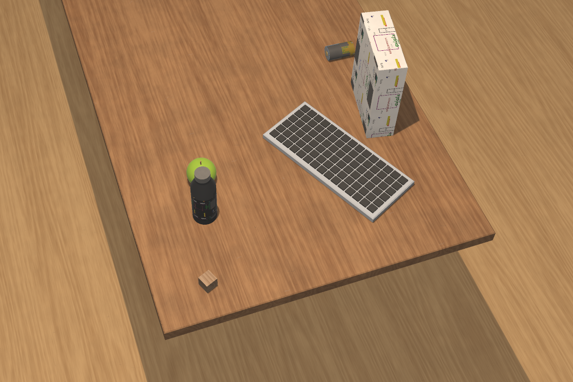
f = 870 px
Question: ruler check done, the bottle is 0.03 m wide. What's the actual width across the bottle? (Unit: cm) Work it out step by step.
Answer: Real size ≈ 3.0 cm (as stated)
No estimate is needed, so the answer is 3.0 cm.
